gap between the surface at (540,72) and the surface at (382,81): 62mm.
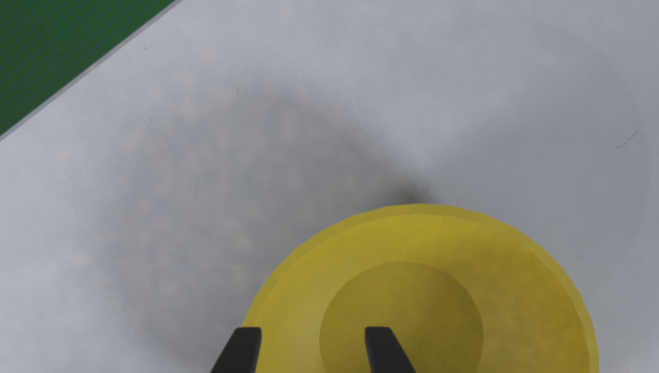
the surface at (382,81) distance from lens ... 229mm.
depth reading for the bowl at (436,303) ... 238mm.
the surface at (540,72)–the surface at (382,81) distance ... 62mm.
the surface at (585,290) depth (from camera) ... 244mm.
